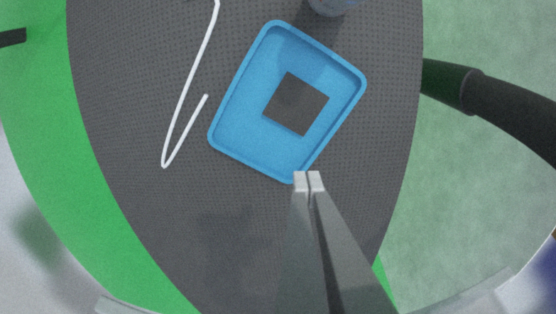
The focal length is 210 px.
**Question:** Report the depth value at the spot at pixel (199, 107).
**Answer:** I'd estimate 29.1 cm.

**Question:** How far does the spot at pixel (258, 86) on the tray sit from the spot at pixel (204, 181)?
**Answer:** My estimate is 19.2 cm.

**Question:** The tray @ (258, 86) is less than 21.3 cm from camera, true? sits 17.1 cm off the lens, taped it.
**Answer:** Yes

